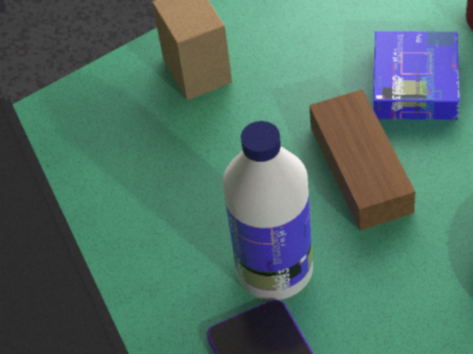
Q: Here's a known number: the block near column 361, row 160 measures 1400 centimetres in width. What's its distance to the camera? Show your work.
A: 1400 centimetres can't be right, so I'll go by the picture.
Physical size ~ 6.0 cm
Edge pixels: (332, 173), (391, 145)
Size in pixels = sqrt((391 - 332)**2 + (173 - 145)**2) = 65 px
Focal length ~ 1260 px
Depth = focal length * physical size / size in pixels = 1260 * 6.0 / 65 = 116.3 cm
